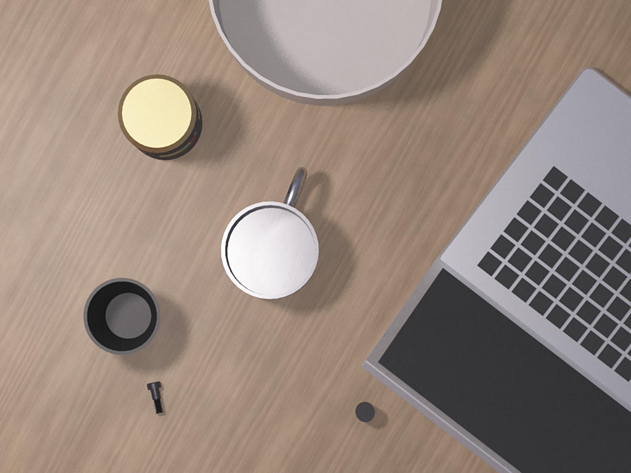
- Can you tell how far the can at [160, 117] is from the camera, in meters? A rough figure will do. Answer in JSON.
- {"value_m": 2.1}
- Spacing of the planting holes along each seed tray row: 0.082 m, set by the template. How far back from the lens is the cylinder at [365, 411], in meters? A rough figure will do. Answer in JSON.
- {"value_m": 2.2}
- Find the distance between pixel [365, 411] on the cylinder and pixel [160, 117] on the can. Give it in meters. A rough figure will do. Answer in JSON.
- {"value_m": 0.3}
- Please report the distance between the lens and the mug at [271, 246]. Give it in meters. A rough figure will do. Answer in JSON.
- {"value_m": 2.2}
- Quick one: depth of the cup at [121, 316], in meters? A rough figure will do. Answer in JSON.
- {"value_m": 2.2}
